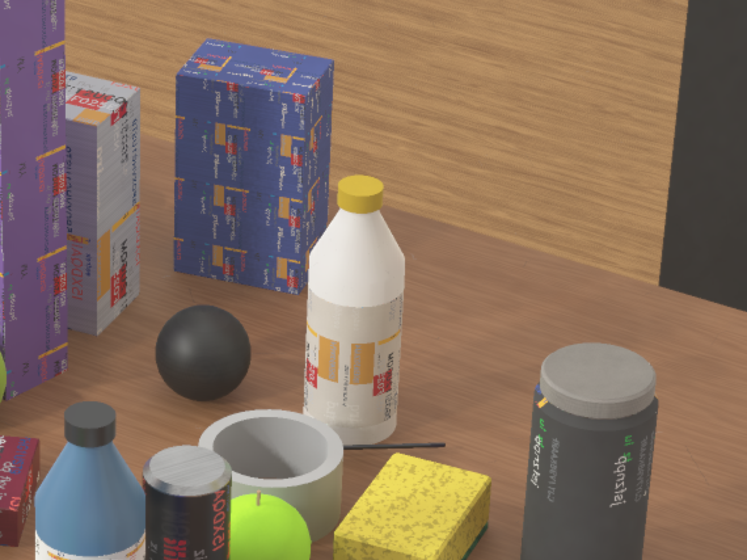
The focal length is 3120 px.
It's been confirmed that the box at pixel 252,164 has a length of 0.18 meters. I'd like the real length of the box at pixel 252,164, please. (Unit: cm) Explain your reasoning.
Real size = 18.0 cm (as stated)
There's nothing to calculate: the length is 18.0 cm.
